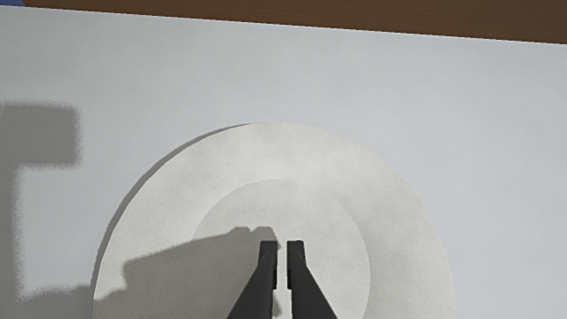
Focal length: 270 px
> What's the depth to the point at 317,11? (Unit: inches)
64.7 inches
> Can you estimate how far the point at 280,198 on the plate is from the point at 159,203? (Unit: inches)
3 inches
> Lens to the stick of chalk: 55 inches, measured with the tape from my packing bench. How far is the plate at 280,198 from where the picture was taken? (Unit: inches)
7.1 inches
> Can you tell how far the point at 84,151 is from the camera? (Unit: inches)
7.8 inches
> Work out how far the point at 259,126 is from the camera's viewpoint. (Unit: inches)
7.7 inches
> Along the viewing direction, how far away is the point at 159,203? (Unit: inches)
6.5 inches
